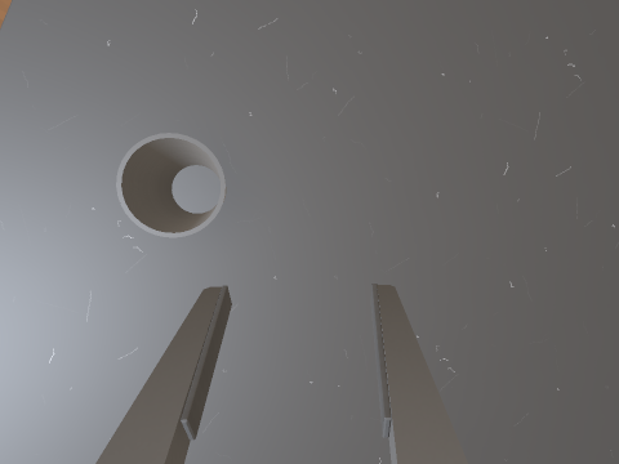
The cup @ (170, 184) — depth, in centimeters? 34.9 cm
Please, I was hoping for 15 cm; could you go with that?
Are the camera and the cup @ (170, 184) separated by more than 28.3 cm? Yes
